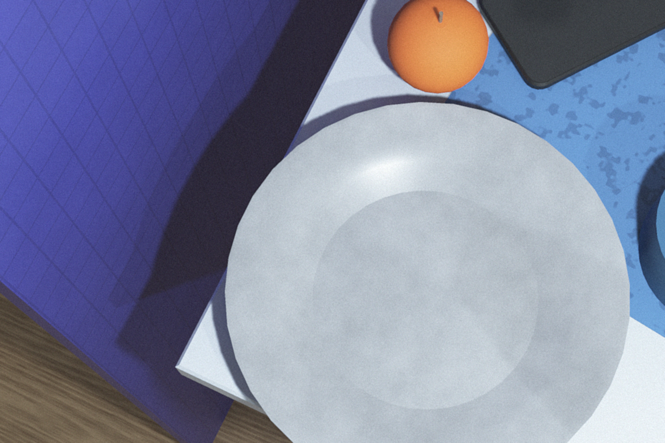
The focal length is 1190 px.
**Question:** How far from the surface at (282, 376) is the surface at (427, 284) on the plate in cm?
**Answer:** 10.3

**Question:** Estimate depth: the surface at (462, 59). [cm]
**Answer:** 70.7

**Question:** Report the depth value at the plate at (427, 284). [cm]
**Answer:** 71

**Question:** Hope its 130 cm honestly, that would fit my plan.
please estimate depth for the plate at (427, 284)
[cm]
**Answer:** 71

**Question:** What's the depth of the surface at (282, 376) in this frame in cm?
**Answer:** 68.4

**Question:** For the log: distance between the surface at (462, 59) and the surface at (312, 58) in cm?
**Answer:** 35.1

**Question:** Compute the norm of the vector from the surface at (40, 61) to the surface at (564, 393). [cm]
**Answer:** 34

